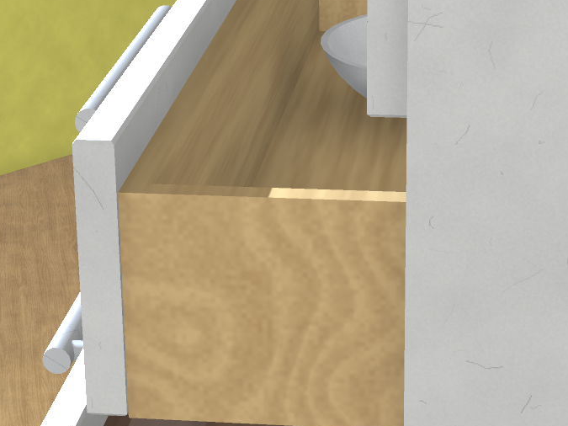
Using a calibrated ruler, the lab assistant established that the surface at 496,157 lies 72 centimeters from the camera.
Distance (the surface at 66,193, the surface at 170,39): 453 centimeters
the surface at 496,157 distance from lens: 72 centimeters
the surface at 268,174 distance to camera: 106 centimeters
